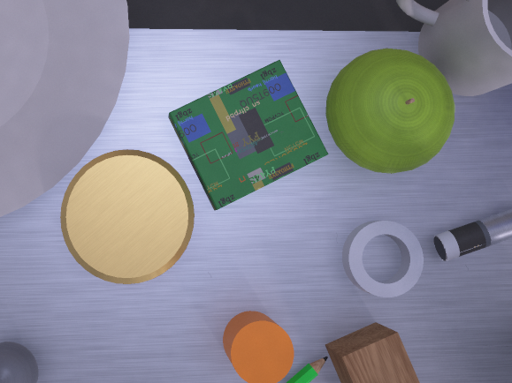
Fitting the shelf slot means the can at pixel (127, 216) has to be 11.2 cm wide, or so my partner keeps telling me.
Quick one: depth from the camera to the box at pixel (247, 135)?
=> Looks like 52.8 cm.
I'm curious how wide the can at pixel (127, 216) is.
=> Somewhere near 8.4 cm.
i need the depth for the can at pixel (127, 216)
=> 50.8 cm, roughly.
